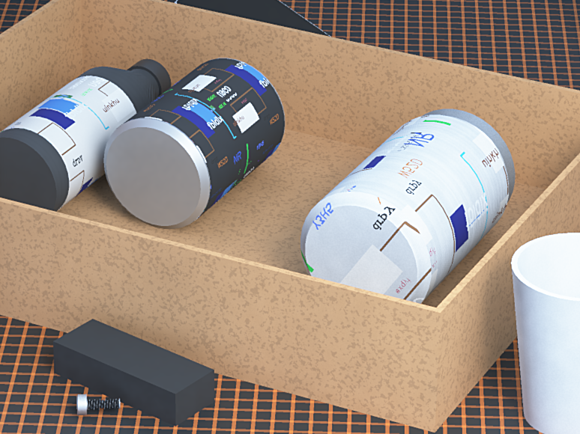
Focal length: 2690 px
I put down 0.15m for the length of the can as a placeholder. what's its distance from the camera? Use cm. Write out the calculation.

Real span ≈ 12.6 cm
Edges: (119, 202), (272, 85)
Span in the image = √((272 - 119)² + (202 - 85)²) = 193 px
Distance from the camera = focal length · real span / span in the image = 2690 · 12.6 / 193 = 175.6 cm
